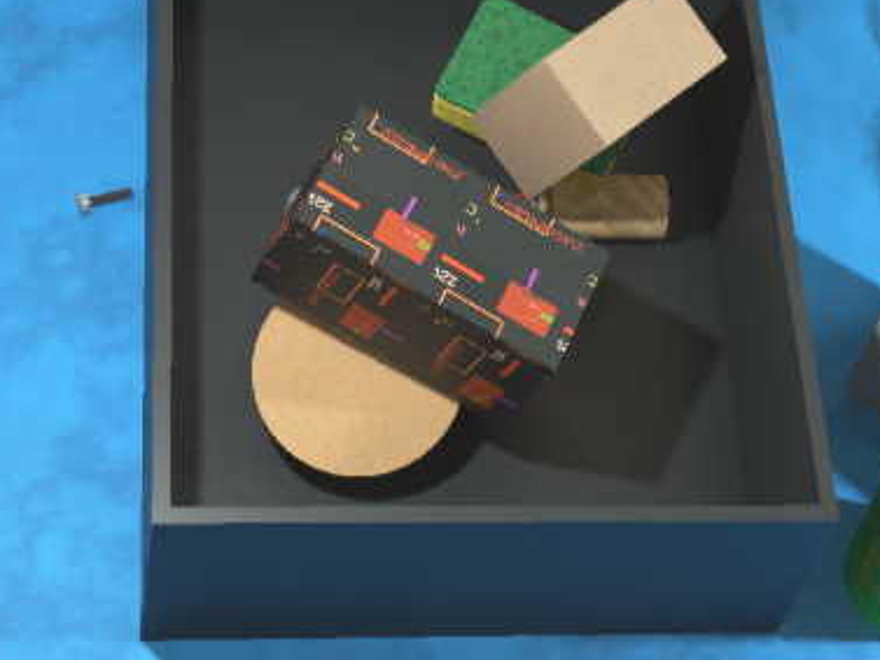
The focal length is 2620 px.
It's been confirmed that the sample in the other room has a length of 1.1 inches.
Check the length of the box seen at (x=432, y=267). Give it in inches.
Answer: 5.4
